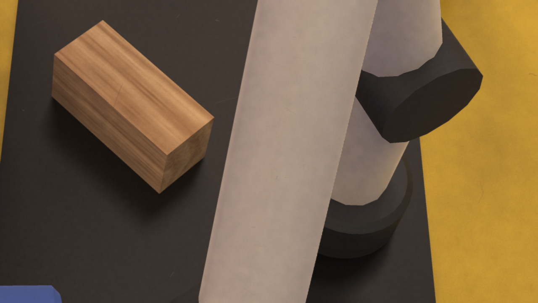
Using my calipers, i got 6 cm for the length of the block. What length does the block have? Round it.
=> 6 cm
